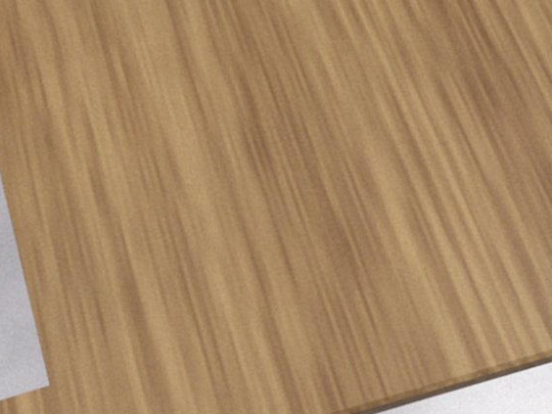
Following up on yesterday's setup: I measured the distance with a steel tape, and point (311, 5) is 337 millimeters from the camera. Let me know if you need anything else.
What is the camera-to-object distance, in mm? 337 millimeters
